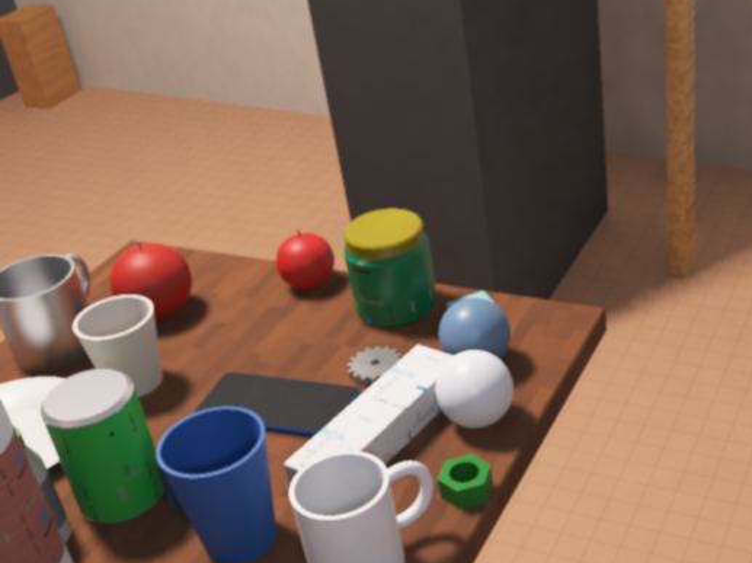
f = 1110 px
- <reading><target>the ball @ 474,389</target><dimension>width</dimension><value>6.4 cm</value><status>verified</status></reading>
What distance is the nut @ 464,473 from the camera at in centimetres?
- Approx. 90.9 cm
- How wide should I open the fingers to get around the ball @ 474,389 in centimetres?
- 6.4 cm
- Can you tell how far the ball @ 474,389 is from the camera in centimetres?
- Approx. 92.7 cm
